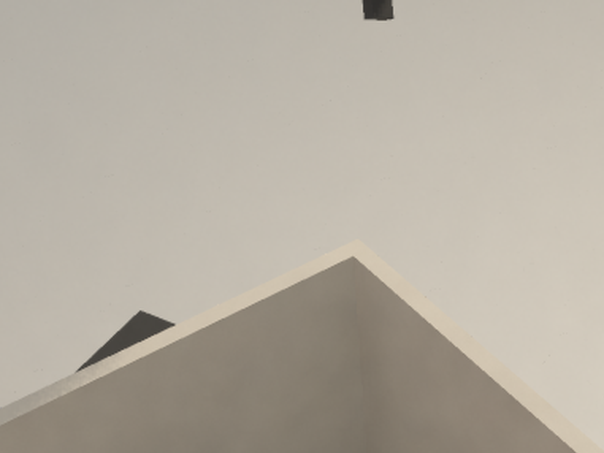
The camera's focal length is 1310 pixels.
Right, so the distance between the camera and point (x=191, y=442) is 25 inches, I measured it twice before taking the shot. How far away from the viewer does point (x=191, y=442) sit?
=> 25 inches from the camera.
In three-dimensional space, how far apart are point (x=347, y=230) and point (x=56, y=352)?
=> I get 23 inches.
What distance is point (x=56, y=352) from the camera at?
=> 89.6 inches from the camera.
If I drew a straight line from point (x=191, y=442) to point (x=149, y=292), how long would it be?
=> I get 69.4 inches.
